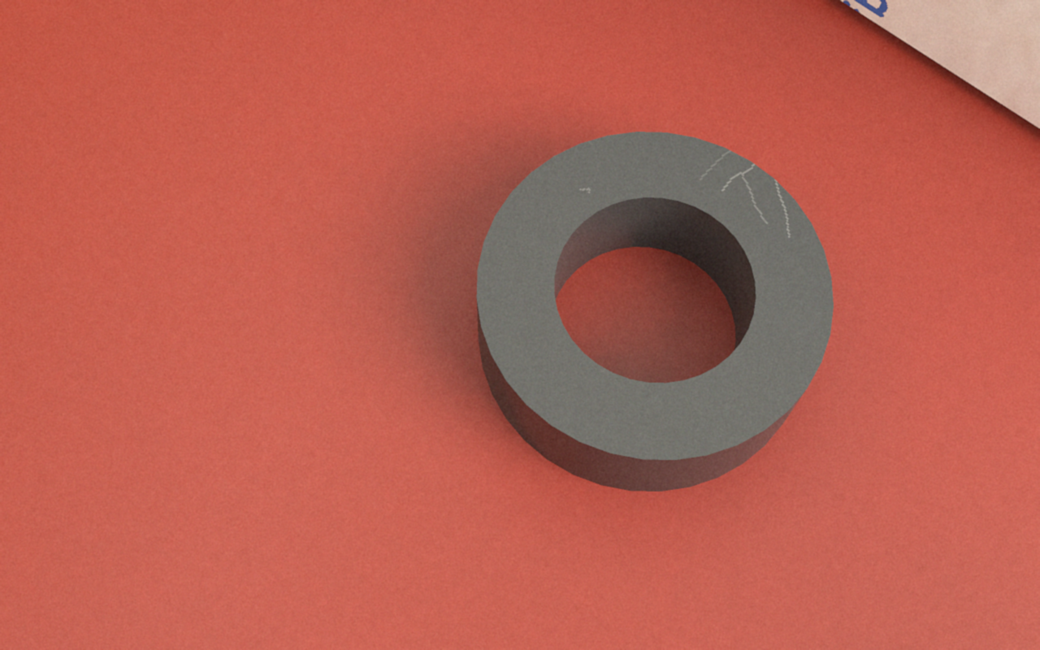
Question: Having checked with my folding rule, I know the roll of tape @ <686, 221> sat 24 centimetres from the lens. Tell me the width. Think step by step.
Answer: Depth = 24.0 cm (from the question)
Edges: (477, 311), (832, 311)
Span in pixels = 832 − 477 = 355 px
Focal length ≈ 1300 px
Physical span = depth × span in pixels / focal length = 24.0 × 355 / 1300 = 6.6 cm
